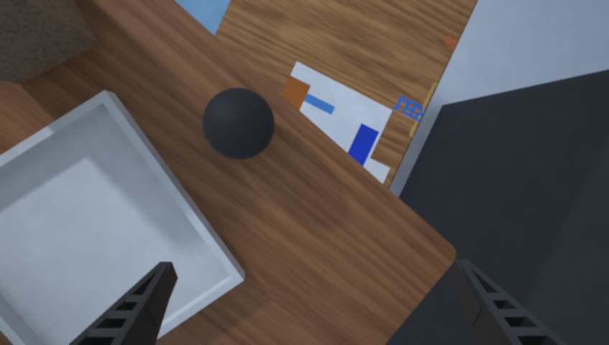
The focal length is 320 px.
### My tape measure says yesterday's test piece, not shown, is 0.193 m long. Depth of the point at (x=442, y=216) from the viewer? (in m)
0.722

